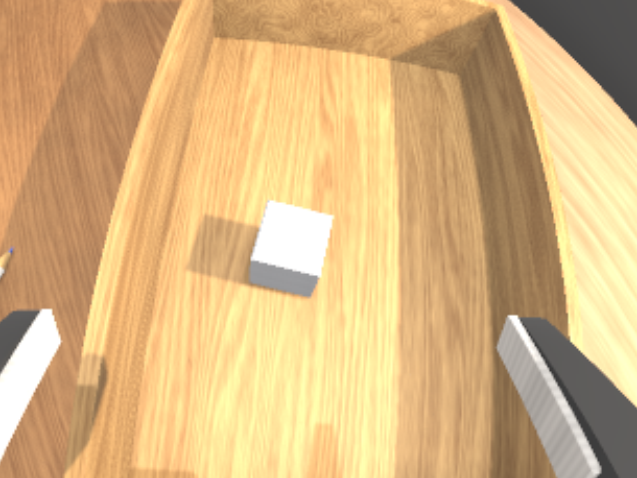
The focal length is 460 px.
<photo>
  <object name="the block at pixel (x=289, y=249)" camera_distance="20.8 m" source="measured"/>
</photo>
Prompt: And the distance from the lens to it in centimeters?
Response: That 20.8 m doesn't fit this picture. I'd estimate 20.8 centimetres.

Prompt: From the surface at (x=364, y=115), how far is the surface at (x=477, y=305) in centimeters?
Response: approx 13.7 centimetres

